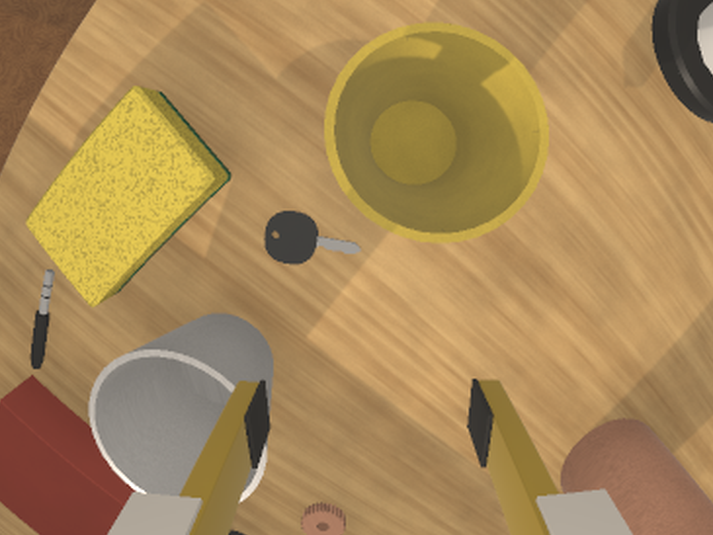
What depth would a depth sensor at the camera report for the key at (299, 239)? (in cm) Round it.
24
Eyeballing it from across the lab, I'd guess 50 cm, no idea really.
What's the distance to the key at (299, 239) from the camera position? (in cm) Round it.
24
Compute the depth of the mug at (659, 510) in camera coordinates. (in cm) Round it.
18
